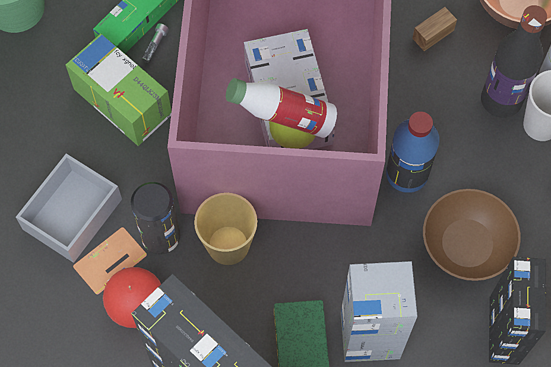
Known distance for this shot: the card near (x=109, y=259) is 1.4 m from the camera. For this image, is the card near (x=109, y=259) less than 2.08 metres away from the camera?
yes
